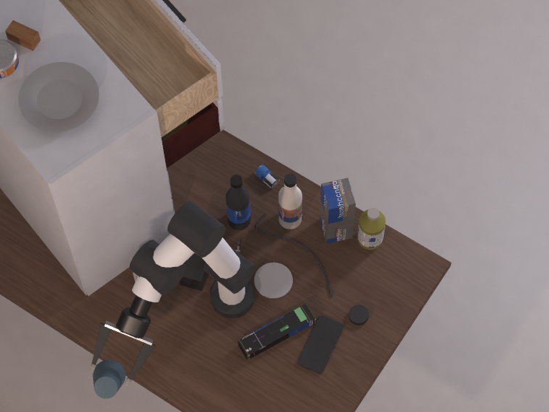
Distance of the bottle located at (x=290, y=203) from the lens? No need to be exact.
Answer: roughly 3.6 m
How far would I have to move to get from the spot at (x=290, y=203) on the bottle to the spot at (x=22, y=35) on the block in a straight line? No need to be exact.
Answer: roughly 0.8 m
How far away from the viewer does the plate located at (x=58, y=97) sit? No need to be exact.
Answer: roughly 3.1 m
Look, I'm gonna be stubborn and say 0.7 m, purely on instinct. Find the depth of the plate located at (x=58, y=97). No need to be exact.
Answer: roughly 3.1 m
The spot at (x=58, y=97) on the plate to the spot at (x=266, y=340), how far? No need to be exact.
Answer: roughly 0.8 m
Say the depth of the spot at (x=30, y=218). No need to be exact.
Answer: roughly 3.6 m
